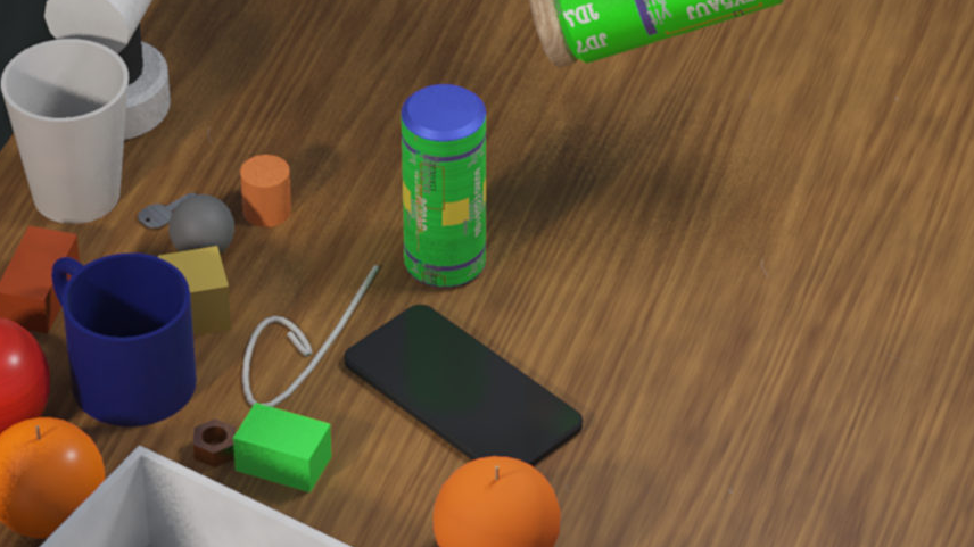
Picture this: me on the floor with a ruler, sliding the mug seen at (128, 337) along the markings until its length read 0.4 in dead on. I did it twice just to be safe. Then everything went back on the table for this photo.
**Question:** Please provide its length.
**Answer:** 0.4 in can't be right. It looks like about 0.4 ft.

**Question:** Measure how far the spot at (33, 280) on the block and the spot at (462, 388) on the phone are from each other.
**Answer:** 0.9 ft.

